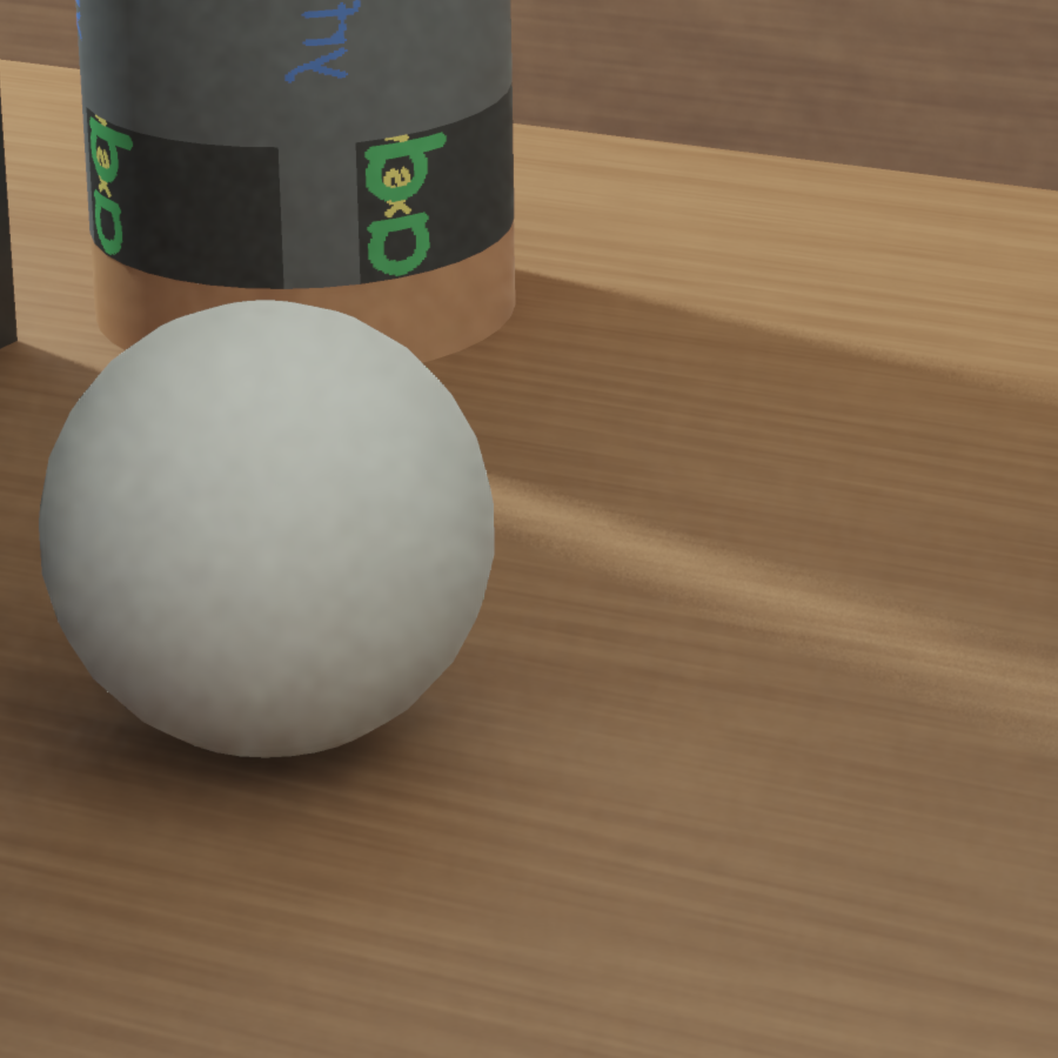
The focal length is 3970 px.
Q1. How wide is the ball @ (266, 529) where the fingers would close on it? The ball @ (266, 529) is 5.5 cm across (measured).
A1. 5.5 cm

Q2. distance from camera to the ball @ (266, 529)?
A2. 46.3 cm

